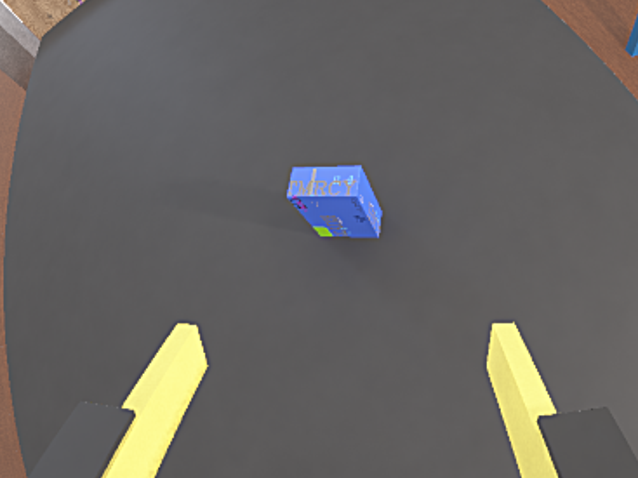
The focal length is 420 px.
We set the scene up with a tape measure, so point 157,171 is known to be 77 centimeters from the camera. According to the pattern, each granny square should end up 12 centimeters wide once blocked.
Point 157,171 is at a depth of 77 centimeters.
